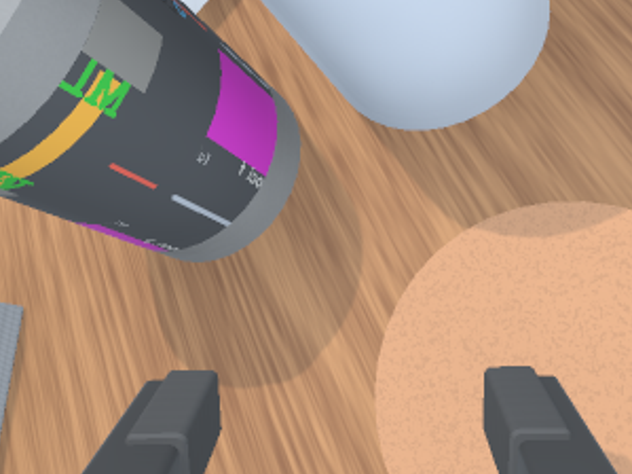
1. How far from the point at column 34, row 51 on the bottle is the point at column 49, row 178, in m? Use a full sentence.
The distance from the point at column 34, row 51 on the bottle to the point at column 49, row 178 is 0.031m.
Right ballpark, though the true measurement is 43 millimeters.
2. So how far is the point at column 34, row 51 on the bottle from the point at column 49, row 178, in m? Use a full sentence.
Measured point to point, the point at column 34, row 51 on the bottle and the point at column 49, row 178 are 0.043m apart.
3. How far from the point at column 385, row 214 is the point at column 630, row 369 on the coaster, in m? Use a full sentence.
Measured point to point, the point at column 630, row 369 on the coaster and the point at column 385, row 214 are 0.101m apart.
